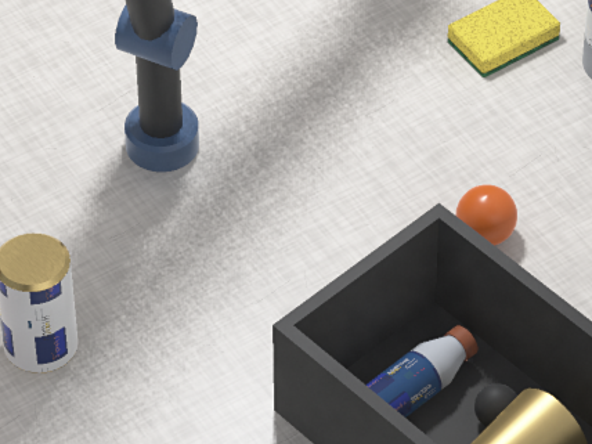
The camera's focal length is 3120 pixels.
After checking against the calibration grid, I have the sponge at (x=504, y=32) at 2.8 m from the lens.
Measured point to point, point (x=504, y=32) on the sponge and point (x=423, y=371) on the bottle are 0.41 m apart.
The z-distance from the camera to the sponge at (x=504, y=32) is 2.8 m.
